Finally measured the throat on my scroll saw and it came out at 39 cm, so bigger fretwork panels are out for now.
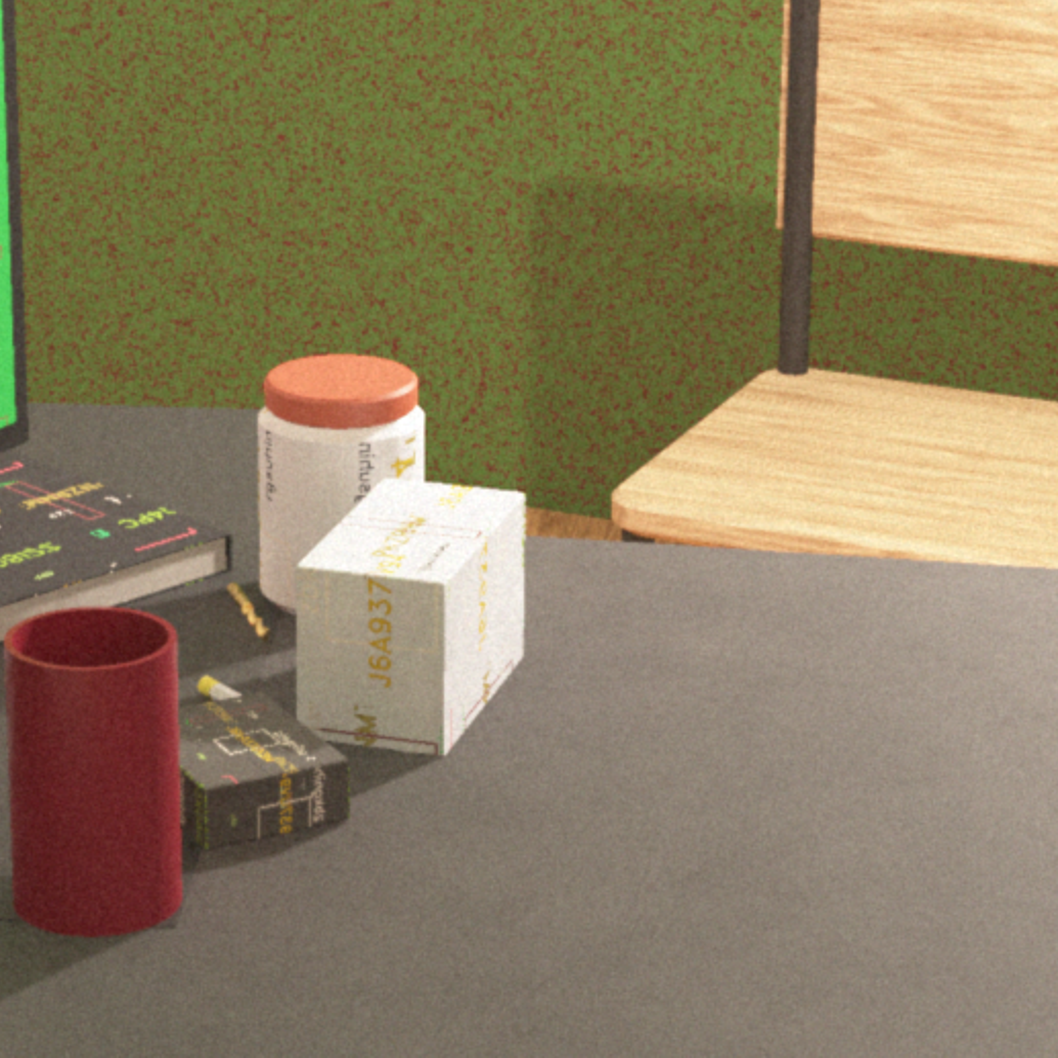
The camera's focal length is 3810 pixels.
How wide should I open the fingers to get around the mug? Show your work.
Distance ≈ 149.0 cm
Edges: (9, 773), (178, 769)
Size in pixels = √((178 - 9)² + (773 - 769)²) = 169 px
True size = distance · size in pixels / focal length = 149.0 · 169 / 3810 = 6.6 cm
